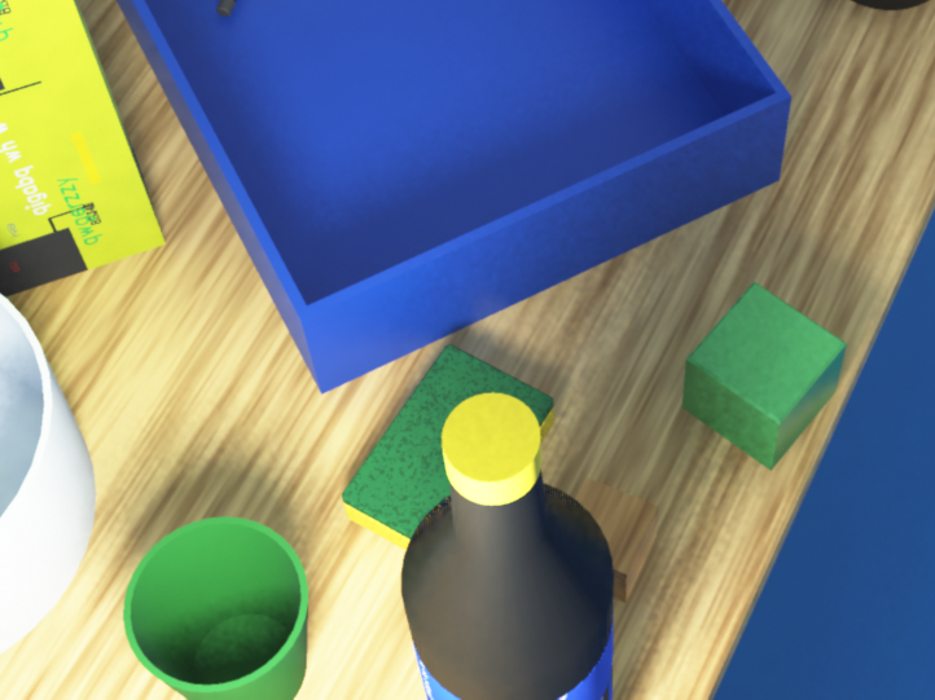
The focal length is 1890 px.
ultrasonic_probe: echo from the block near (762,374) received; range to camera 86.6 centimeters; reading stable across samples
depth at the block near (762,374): 86.6 centimeters
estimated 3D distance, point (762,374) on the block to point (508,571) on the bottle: 26.6 centimeters
